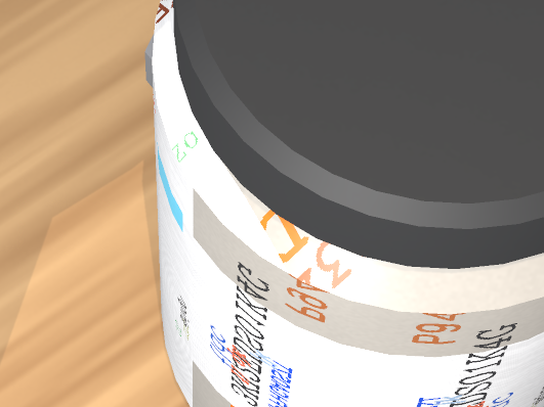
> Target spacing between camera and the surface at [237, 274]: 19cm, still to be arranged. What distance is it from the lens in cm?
23.8
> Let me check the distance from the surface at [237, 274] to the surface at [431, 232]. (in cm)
3.4
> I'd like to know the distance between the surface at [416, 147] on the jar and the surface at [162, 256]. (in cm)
7.3
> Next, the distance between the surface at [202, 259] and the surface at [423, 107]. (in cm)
4.4
